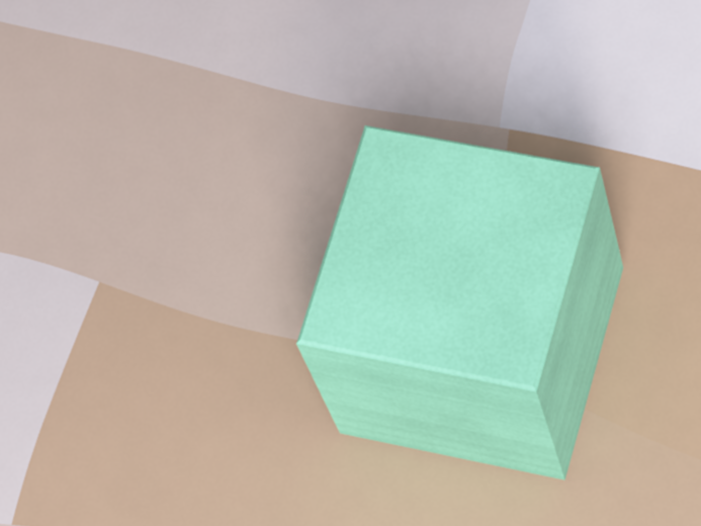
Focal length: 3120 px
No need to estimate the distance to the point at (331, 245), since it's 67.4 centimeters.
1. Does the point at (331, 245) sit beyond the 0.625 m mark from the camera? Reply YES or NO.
YES.
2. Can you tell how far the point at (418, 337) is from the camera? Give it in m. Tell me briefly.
The camera is 0.661 m from the point at (418, 337).
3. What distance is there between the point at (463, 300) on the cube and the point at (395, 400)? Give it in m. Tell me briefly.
I get 0.032 m.
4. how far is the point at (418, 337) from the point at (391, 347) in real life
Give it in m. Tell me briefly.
I get 0.006 m.
